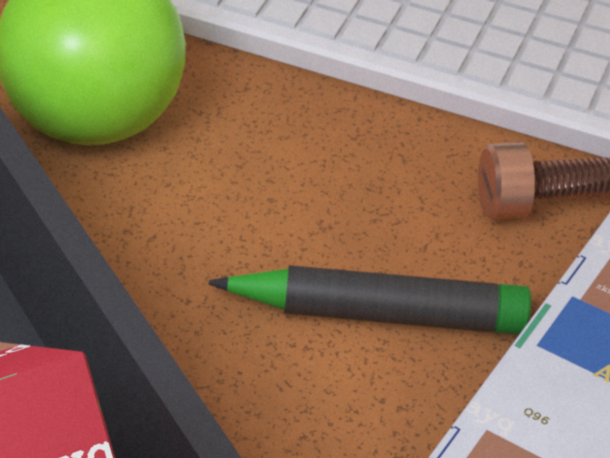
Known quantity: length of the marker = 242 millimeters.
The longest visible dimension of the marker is 242 millimeters.
